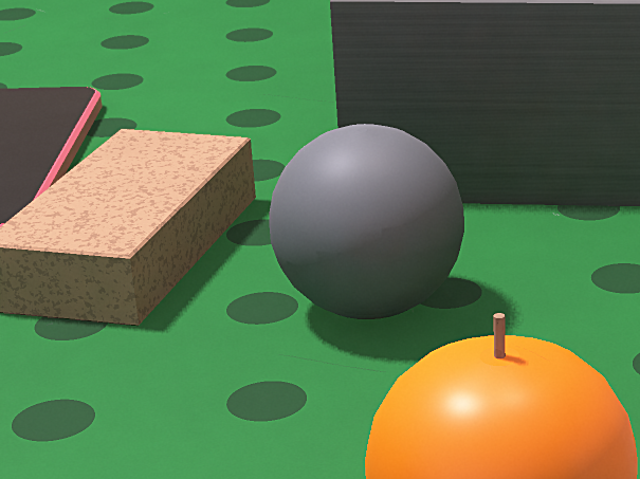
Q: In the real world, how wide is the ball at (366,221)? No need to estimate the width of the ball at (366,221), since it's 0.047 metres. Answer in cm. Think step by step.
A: Real size ≈ 4.7 cm (from the question)
There's nothing to calculate: the width is 4.7 cm.
